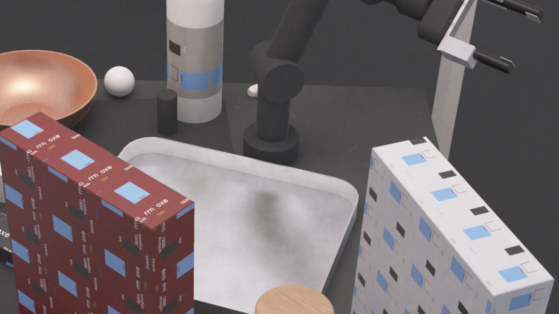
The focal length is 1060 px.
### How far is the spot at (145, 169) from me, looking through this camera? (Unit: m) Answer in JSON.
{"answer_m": 1.38}

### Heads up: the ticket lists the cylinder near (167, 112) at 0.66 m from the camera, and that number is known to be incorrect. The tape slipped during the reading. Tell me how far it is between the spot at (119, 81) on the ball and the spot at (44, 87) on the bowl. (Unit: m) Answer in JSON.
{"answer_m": 0.11}

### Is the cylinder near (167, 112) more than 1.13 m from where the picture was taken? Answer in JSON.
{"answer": true}

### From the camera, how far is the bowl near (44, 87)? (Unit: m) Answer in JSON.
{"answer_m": 1.5}

